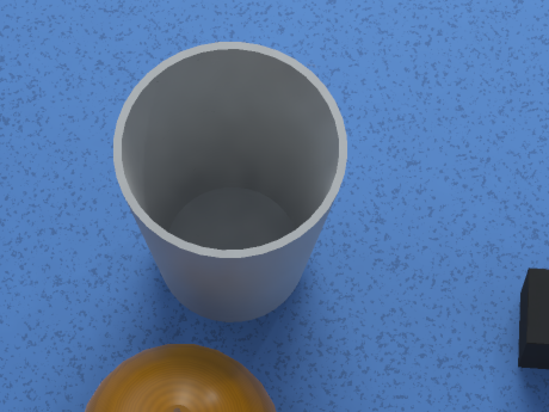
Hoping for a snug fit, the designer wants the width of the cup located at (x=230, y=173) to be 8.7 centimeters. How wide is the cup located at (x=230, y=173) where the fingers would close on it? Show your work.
Depth ≈ 83.9 cm
Opposite edges: (137, 224), (342, 125)
Span in the image = √((342 - 137)² + (224 - 125)²) = 228 px
Focal length ≈ 2340 px
Actual span = depth · span in the image / focal length = 83.9 · 228 / 2340 = 8.2 cm
